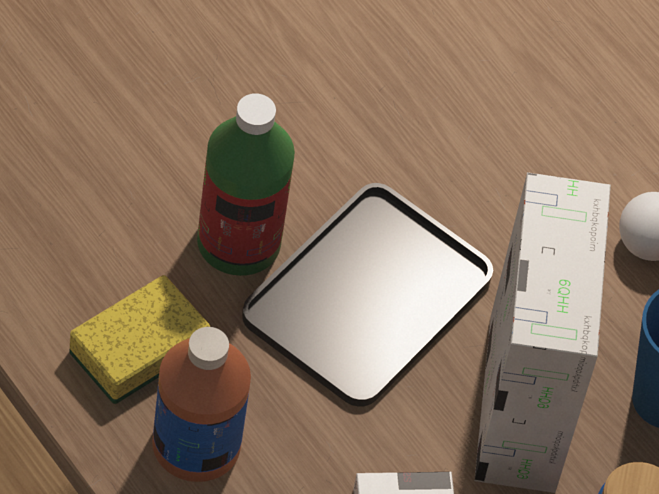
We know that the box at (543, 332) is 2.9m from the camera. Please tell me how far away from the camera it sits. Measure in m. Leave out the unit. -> 2.9
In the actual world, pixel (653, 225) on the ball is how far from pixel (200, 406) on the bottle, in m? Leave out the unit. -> 0.52
